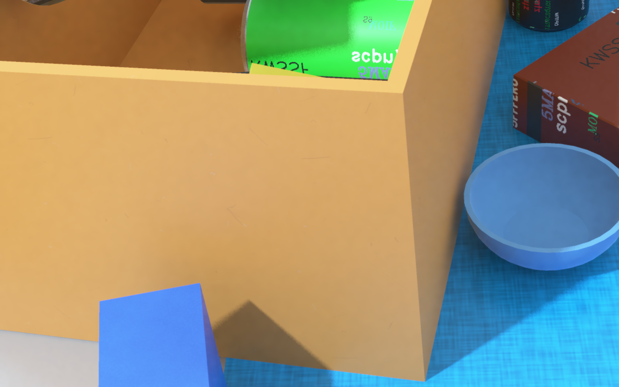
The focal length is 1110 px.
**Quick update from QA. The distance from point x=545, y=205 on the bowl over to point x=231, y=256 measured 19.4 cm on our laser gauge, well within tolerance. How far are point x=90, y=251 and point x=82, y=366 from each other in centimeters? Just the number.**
7.1

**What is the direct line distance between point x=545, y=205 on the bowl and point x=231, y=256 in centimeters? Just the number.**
19.4

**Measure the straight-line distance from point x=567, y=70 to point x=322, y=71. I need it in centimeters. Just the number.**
14.5

